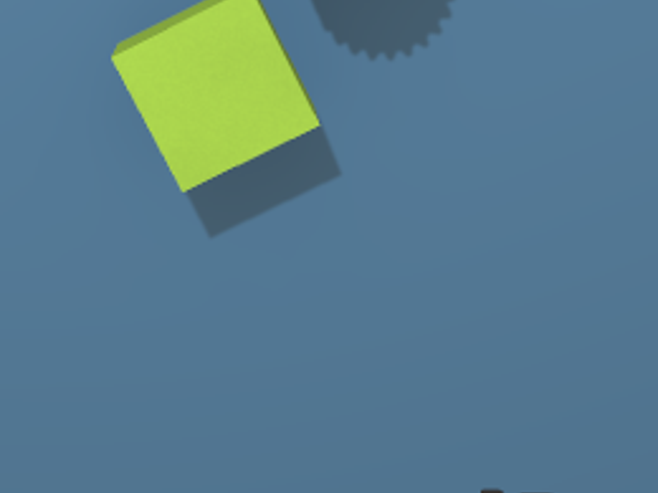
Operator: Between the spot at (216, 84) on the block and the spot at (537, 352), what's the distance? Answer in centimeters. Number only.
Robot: 9.3
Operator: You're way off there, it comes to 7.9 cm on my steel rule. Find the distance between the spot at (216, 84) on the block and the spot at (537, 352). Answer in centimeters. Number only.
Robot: 7.9
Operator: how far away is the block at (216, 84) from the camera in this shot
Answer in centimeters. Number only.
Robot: 22.3
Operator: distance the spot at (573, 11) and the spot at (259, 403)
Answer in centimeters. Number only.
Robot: 9
